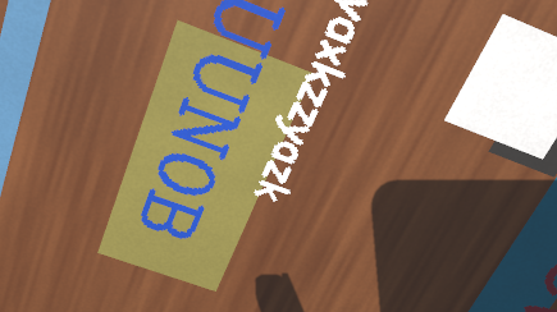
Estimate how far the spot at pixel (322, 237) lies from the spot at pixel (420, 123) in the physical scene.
3.7 cm
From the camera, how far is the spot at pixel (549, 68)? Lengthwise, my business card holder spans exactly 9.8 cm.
16.3 cm
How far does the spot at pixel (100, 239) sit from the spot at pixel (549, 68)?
11 cm
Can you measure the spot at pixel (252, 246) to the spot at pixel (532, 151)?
6.8 cm
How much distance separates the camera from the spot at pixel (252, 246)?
18.9 cm
